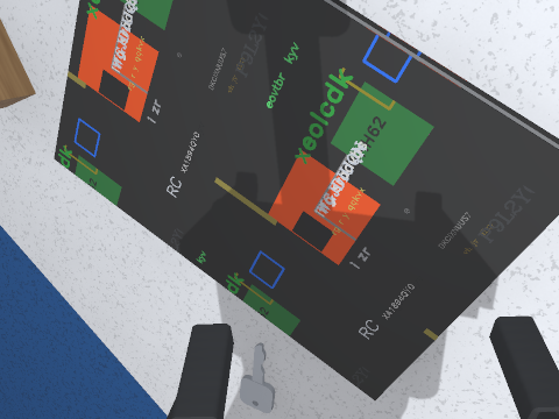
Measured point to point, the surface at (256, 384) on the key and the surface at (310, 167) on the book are 15 cm apart.
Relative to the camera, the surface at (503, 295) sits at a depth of 18 cm.
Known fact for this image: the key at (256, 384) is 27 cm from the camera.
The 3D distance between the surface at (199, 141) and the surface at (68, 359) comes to 187 cm.
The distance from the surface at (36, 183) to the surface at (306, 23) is 21 cm.
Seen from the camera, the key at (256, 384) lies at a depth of 27 cm.
